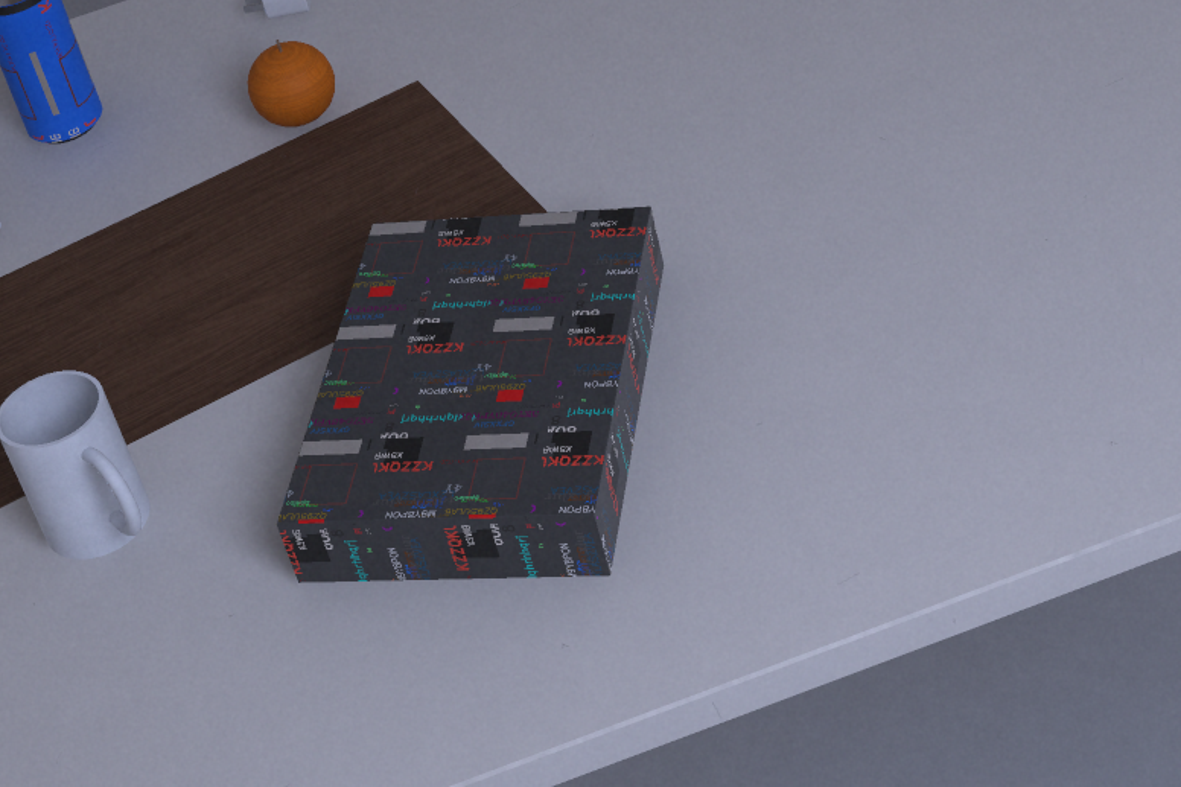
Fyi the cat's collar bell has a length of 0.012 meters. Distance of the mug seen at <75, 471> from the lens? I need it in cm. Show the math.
True size ≈ 11.9 cm
Edges: (35, 378), (113, 550)
Apparent size = sqrt((113 - 35)^2 + (550 - 378)^2) = 189 px
Focal length ≈ 2440 px
Depth = focal length * true size / apparent size = 2440 * 11.9 / 189 = 153.6 cm
